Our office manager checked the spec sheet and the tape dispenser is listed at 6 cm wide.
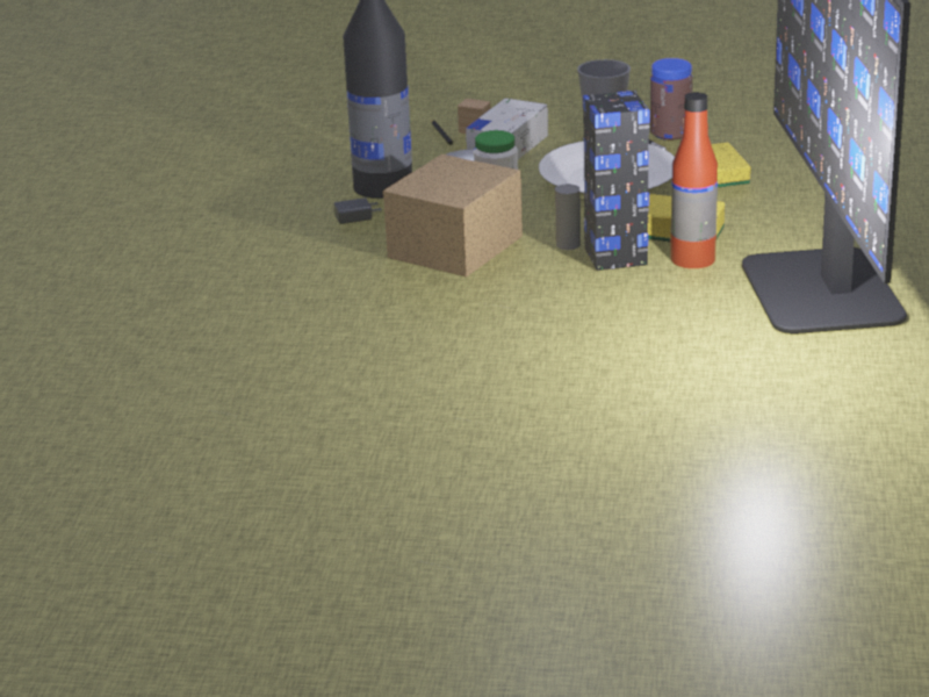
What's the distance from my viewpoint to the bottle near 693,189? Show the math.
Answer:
Actual size ~ 5.8 cm
Edges: (671, 180), (716, 180)
Size in the image = 716 - 671 = 45 px
Focal length ~ 1980 px
Distance = focal length * actual size / size in the image = 1980 * 5.8 / 45 = 255.2 cm
